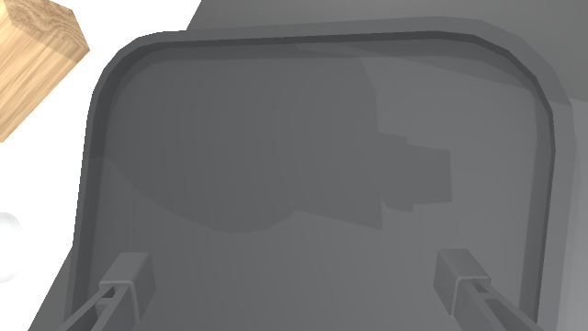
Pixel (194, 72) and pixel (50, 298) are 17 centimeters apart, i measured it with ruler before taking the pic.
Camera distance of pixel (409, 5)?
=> 16.5 centimeters.
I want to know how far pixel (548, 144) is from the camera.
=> 14 centimeters.
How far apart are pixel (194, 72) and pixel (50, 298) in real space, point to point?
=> 17 centimeters.
